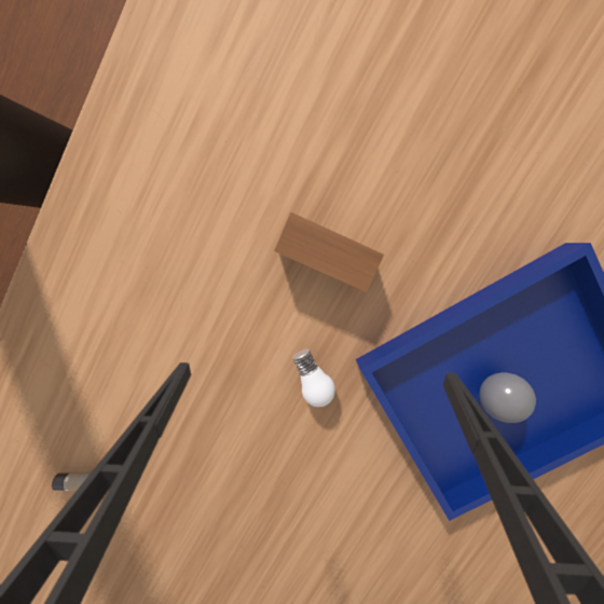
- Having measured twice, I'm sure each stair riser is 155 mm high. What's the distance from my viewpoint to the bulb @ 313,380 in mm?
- 279 mm
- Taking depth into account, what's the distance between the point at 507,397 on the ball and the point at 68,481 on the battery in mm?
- 380 mm
